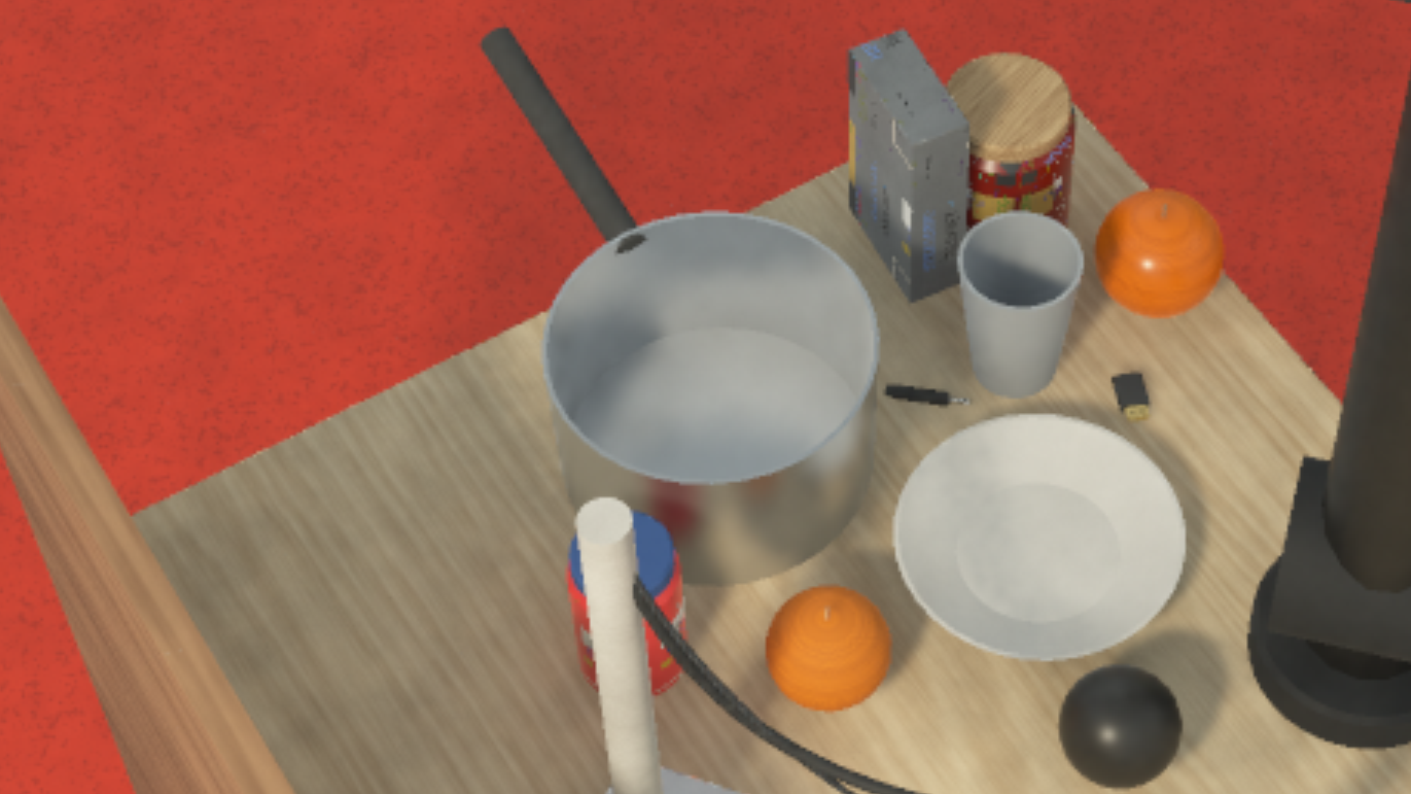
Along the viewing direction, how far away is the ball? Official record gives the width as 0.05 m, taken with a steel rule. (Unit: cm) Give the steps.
Physical size ≈ 5.0 cm (given)
Endpoints: (1060, 726), (1180, 726)
Size in pixels = 1180 - 1060 = 120 px
Focal length ≈ 3140 px
Depth = focal length * physical size / size in pixels = 3140 * 5.0 / 120 = 130.8 cm
